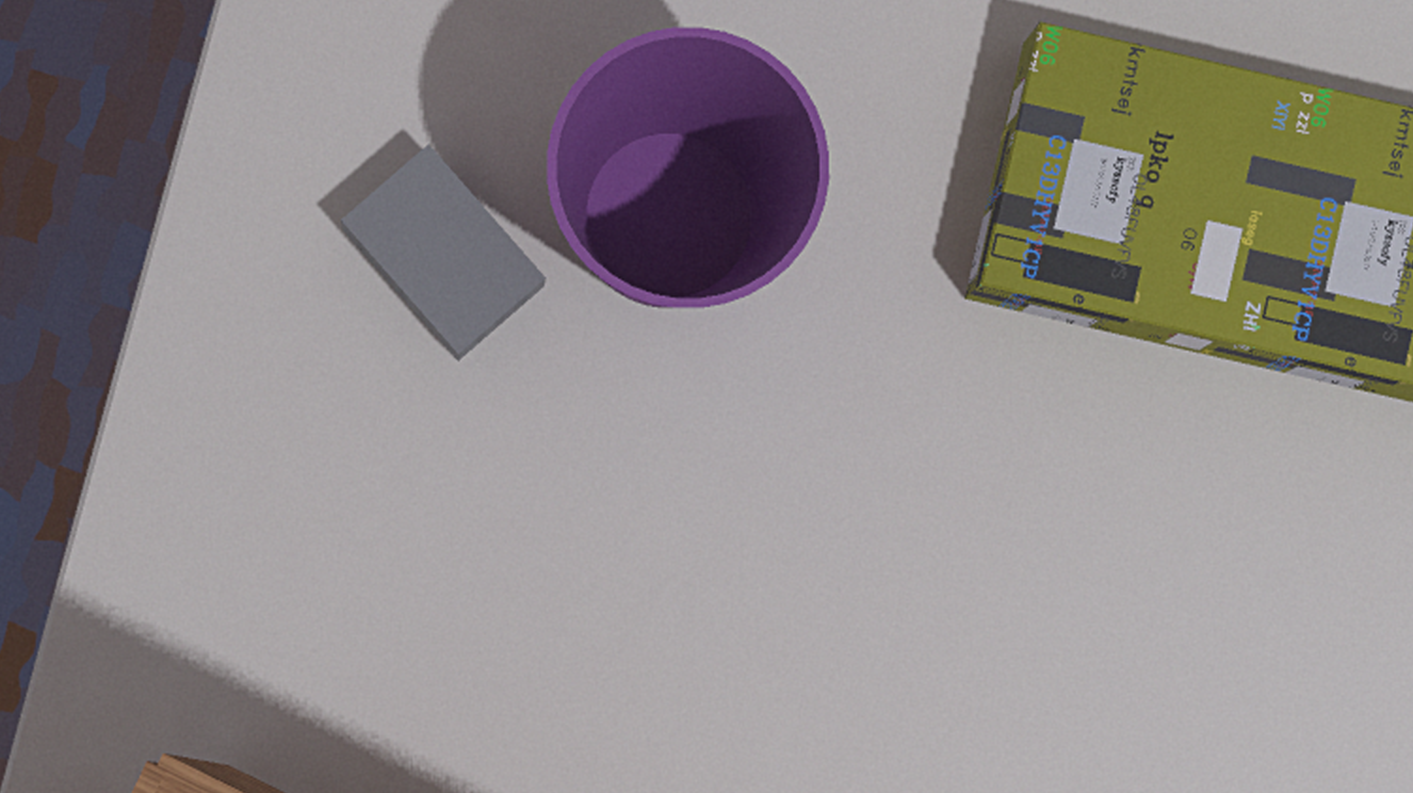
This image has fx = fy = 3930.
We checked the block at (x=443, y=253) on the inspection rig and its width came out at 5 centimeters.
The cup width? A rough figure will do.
11 centimeters
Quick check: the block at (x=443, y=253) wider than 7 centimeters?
no
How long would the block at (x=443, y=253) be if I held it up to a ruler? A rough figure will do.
8 centimeters
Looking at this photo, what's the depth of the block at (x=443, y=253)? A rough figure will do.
163 centimeters
